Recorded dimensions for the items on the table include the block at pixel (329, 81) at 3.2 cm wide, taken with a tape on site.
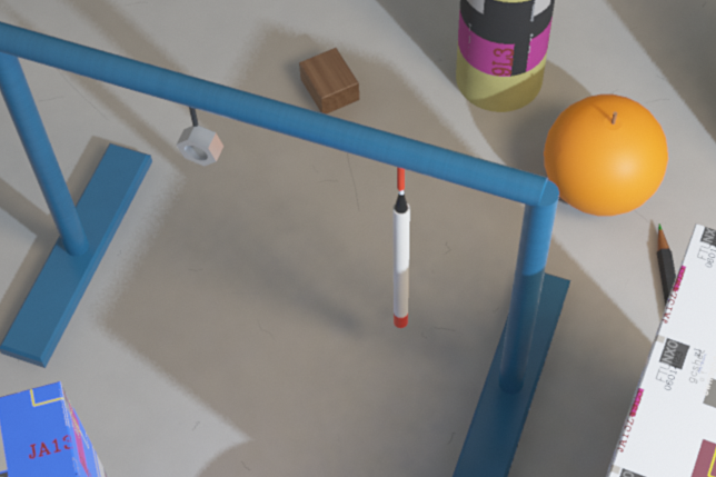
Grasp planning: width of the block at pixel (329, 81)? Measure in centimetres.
3.2 cm
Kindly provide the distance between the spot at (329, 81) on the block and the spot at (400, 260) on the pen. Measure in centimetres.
23.1 cm
